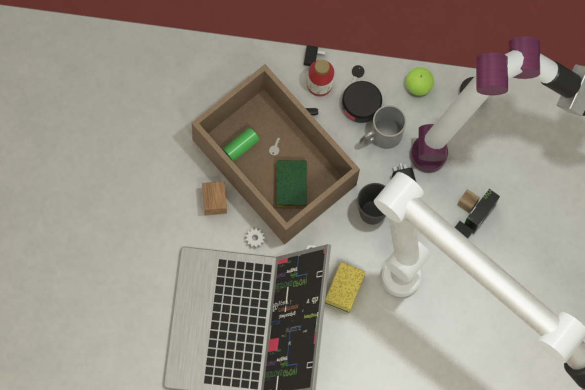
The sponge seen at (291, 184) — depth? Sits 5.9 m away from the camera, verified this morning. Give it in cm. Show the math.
Distance = 590.0 cm, as given
So the depth is 590.0 cm.
